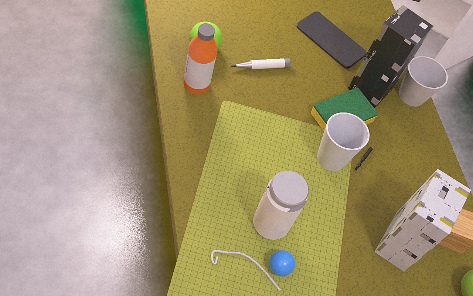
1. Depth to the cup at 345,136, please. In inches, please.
43.2
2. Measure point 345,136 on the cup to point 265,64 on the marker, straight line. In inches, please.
9.1
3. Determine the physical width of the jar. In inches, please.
2.5
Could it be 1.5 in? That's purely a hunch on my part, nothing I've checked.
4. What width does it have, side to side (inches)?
2.5
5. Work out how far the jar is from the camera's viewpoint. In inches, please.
35.3
